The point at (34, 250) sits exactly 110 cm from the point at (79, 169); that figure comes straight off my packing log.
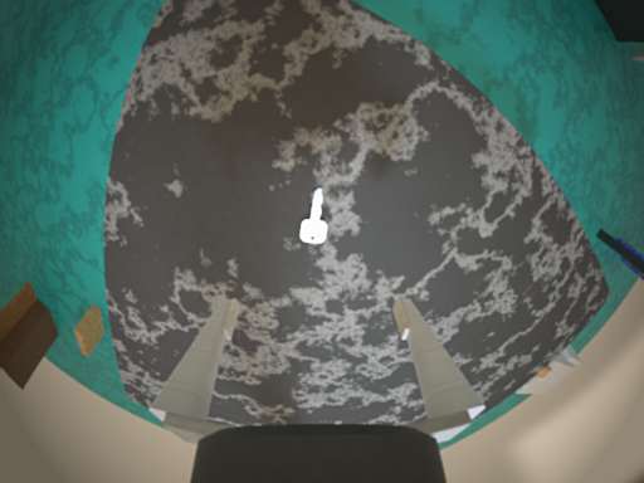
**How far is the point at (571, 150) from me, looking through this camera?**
about 85.5 cm

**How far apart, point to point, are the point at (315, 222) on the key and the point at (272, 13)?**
about 15.1 cm

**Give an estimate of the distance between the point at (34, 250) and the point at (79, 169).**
110 cm

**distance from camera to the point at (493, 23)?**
about 61.5 cm

